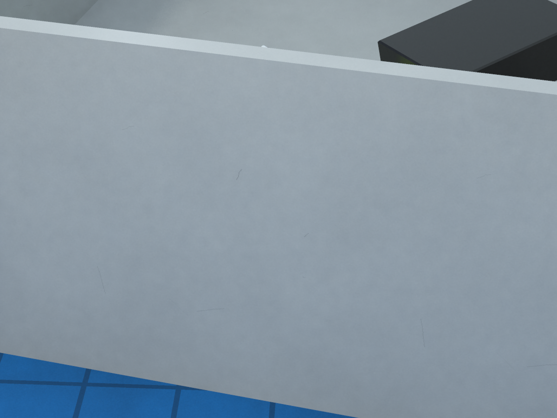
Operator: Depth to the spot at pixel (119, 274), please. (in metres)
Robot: 0.534 m
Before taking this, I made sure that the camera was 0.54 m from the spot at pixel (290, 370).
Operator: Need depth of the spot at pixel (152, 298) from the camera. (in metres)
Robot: 0.538 m
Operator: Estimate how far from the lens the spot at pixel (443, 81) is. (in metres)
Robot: 0.446 m
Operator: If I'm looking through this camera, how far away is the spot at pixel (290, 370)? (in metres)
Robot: 0.54 m
